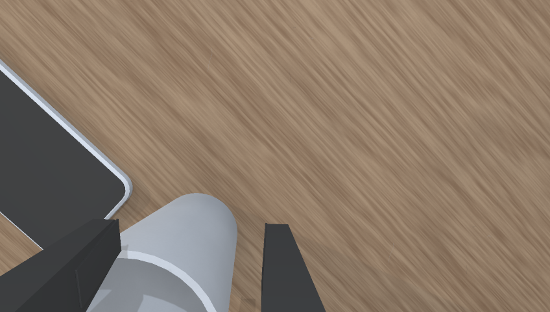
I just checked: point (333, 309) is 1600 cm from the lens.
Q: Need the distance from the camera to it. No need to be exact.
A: Roughly 27 cm. The 1600 cm figure must have the wrong number or unit.
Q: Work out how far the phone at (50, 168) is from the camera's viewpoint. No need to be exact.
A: 26 cm
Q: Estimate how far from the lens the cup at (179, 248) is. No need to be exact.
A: 17 cm
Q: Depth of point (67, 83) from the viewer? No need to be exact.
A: 26 cm
